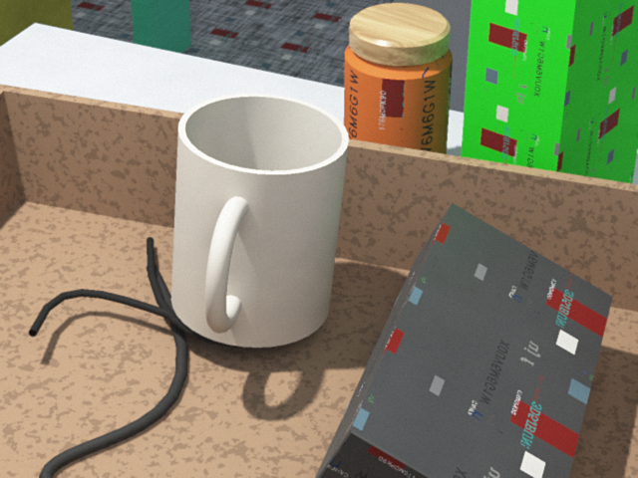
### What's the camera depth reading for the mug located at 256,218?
About 0.66m.

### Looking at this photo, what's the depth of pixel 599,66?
Around 0.738m.

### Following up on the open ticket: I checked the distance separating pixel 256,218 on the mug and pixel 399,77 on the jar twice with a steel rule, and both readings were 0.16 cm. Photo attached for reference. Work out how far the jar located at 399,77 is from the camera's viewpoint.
Roughly 0.778m.

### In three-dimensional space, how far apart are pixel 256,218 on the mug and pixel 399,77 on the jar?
About 0.16m, going by the photo. Is 0.16 cm a typo?

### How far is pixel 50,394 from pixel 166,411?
Approximately 0.059m.

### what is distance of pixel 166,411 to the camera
Roughly 0.68m from the viewpoint.

